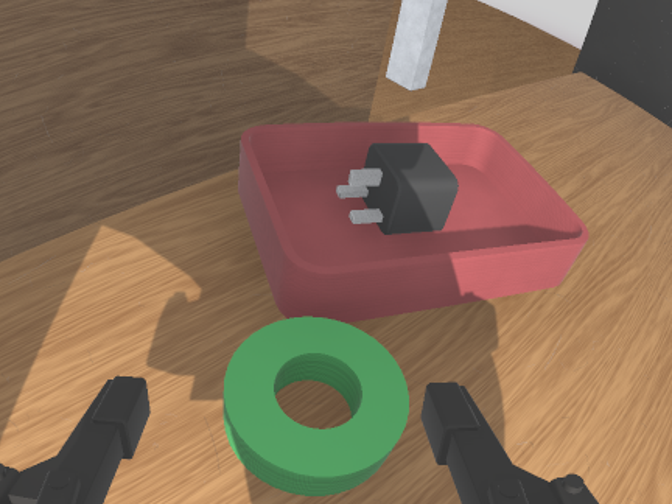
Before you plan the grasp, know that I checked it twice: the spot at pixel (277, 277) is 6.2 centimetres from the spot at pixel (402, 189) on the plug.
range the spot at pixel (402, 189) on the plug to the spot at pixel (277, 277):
6.2 centimetres
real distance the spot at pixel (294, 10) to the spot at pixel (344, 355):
51.8 centimetres
